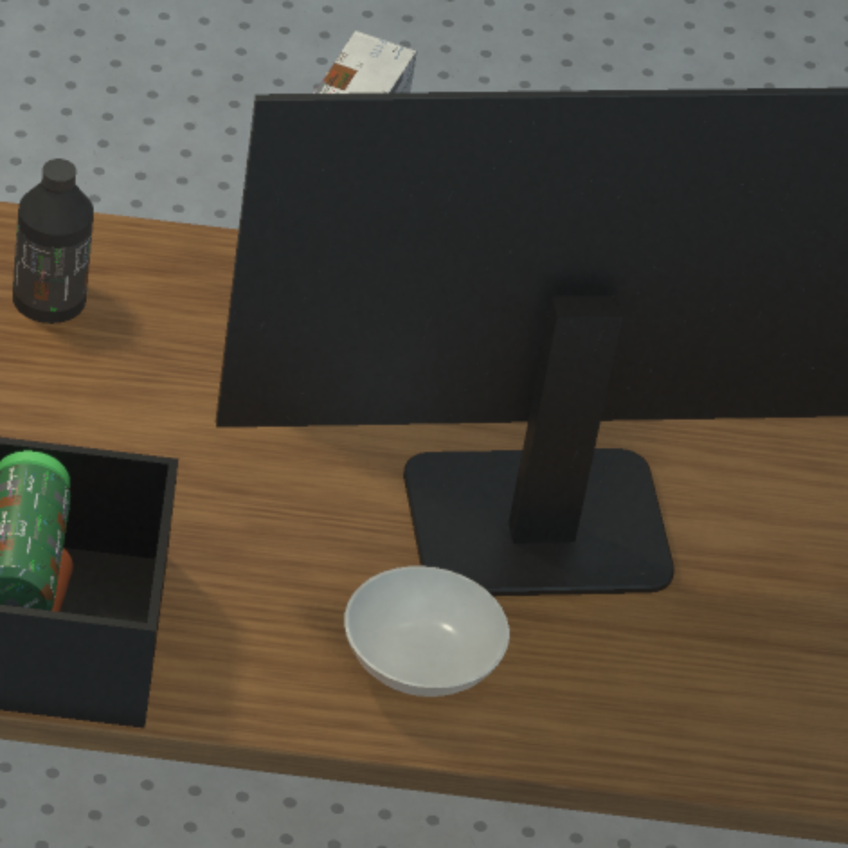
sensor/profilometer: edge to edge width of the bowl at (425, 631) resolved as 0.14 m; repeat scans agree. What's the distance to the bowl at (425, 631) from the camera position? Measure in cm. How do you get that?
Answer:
Actual size = 14.0 cm, as given
Opposite edges: (347, 611), (504, 651)
Apparent size = sqrt((504 - 347)^2 + (651 - 611)^2) = 162 px
Focal length ≈ 4460 px
Distance = focal length * actual size / apparent size = 4460 * 14.0 / 162 = 385.4 cm
